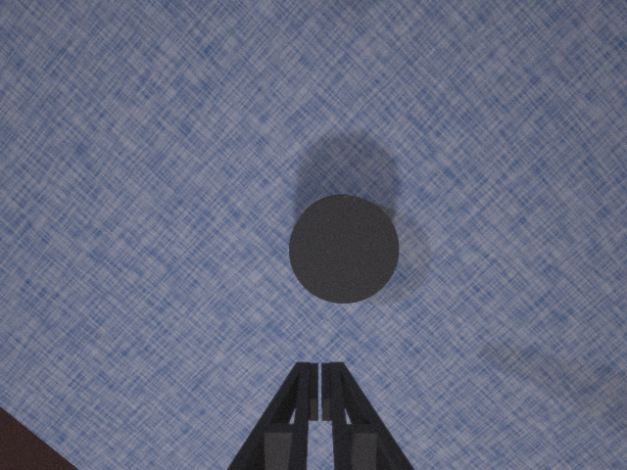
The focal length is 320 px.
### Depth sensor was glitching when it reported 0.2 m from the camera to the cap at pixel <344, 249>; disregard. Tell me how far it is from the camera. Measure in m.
Close to 0.158 m.

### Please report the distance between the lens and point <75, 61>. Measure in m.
0.169 m.

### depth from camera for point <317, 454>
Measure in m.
Roughly 0.199 m from the viewpoint.

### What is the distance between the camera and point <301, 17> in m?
Maybe 0.164 m.

